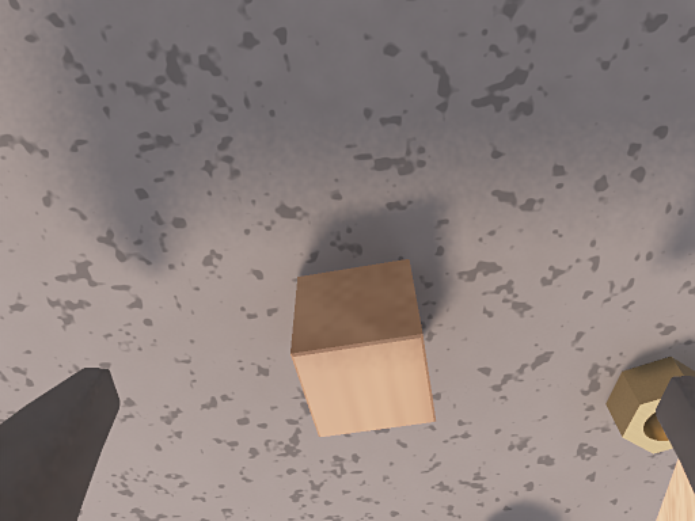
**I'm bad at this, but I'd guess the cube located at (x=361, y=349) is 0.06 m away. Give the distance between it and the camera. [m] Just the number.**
0.1

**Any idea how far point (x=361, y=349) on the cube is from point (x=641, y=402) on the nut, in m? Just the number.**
0.07

